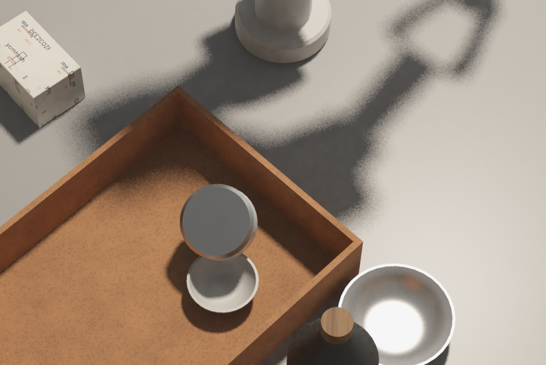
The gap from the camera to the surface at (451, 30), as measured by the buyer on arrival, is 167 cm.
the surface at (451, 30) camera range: 167 cm
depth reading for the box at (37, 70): 156 cm
